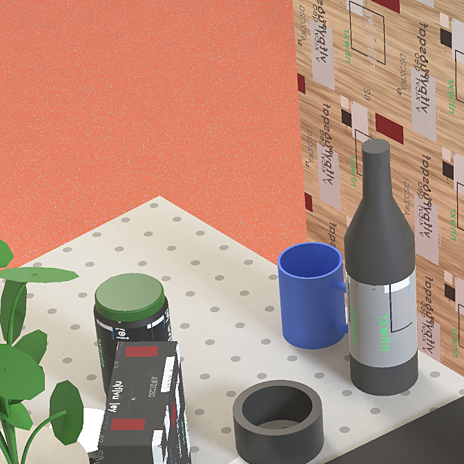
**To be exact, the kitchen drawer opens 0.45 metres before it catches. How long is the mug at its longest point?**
0.12 metres or so.

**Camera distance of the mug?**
Roughly 2.45 metres.

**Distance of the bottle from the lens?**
The depth is 2.32 metres.

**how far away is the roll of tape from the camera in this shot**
Approximately 2.3 metres.

